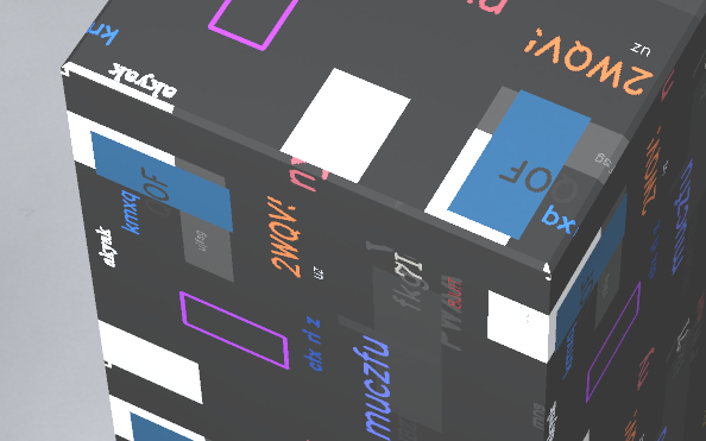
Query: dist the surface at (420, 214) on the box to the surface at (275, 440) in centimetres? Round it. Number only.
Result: 7
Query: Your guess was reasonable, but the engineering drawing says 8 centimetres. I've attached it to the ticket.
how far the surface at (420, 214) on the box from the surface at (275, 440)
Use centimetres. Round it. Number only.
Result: 8
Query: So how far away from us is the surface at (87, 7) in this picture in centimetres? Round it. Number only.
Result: 76
